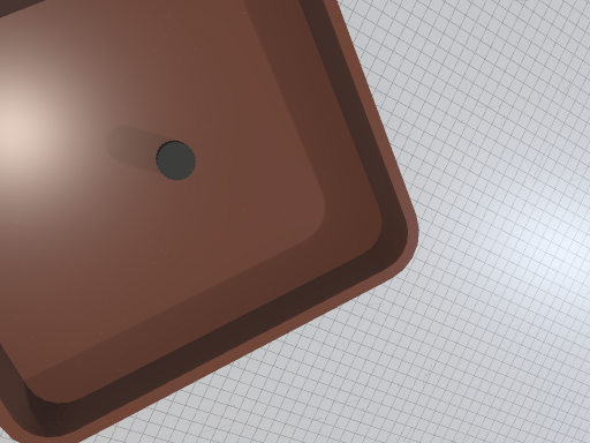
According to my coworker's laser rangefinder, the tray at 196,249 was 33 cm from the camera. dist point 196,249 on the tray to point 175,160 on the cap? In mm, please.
Approximately 59 mm
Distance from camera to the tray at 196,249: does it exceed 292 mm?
Yes
